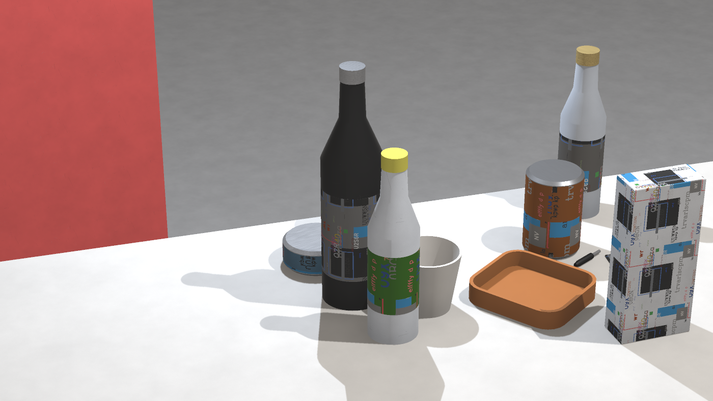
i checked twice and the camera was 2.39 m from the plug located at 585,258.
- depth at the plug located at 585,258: 2.39 m
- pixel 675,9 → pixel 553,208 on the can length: 3.92 m
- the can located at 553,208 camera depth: 2.36 m
